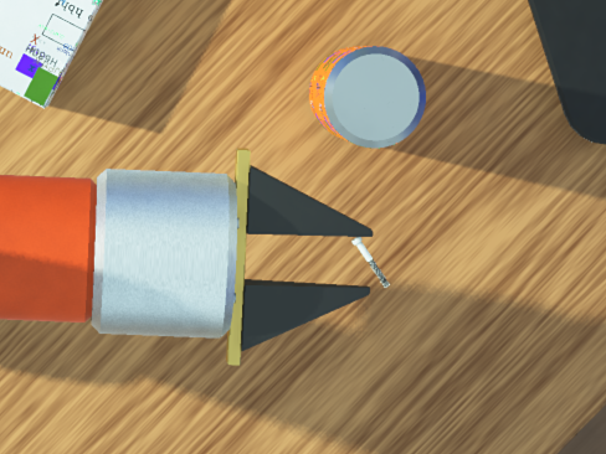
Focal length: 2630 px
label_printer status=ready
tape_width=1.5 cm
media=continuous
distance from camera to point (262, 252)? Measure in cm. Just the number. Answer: 149.8
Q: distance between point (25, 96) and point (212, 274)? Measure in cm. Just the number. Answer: 29.7
